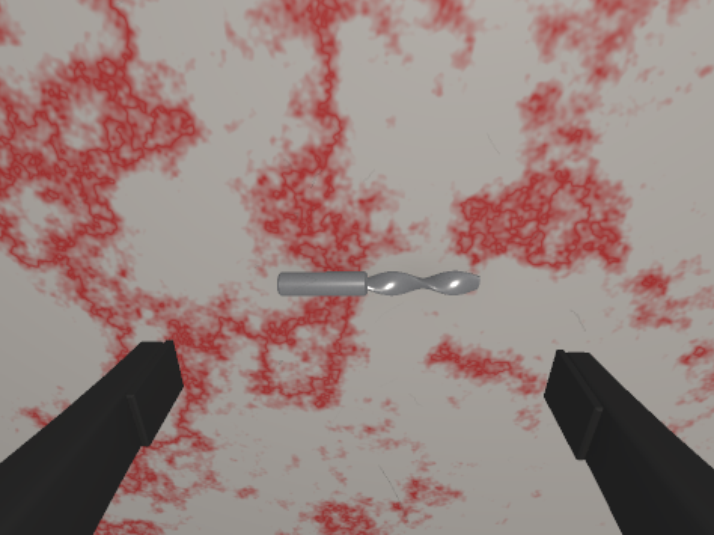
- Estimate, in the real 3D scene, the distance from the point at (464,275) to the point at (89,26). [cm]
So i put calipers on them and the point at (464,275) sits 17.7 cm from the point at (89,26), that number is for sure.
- 17.7 cm
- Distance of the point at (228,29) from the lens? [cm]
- 14.9 cm
